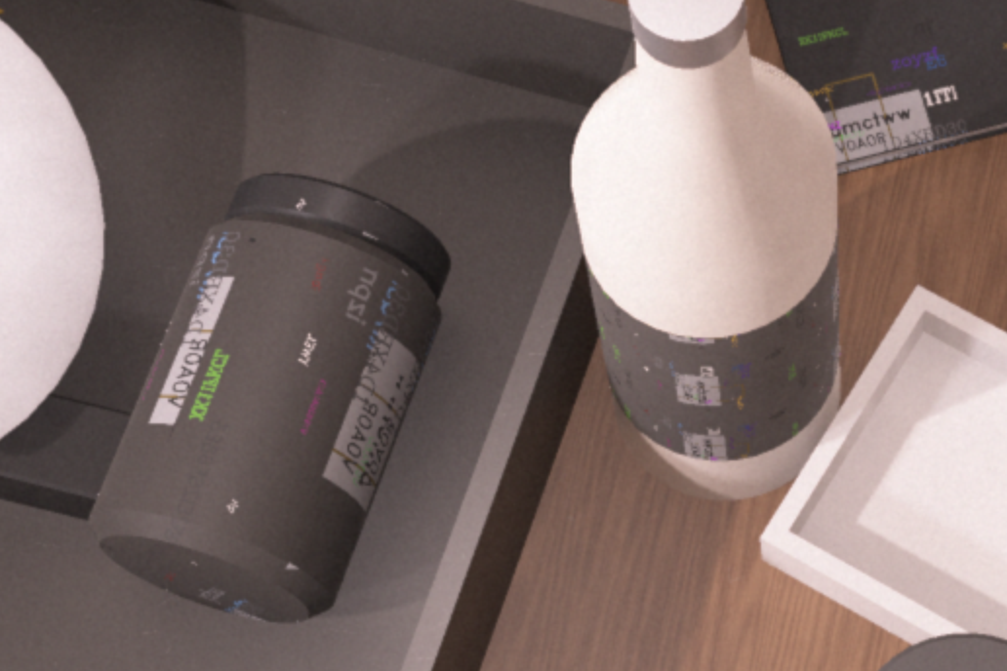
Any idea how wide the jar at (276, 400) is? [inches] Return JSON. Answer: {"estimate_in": 3.1}
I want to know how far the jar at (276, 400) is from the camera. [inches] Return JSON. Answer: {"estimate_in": 41.7}
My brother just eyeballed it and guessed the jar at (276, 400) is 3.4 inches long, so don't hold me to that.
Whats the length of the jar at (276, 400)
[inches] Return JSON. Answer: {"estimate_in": 5.5}
